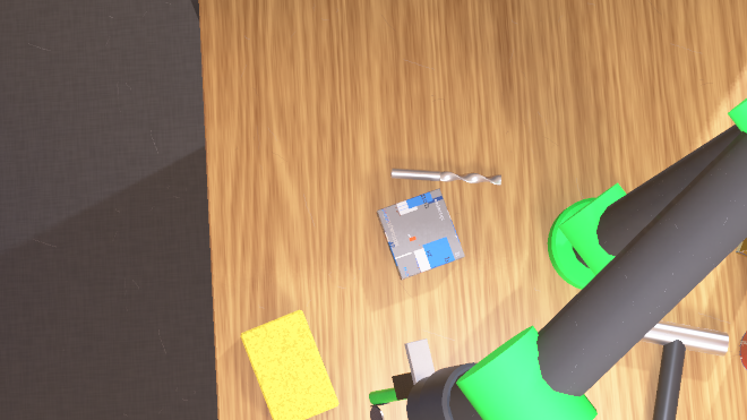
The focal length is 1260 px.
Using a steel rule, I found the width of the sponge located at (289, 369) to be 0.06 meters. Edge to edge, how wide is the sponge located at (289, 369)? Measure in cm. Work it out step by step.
Actual size = 6.0 cm (your figure)
Answer: 6.0 cm
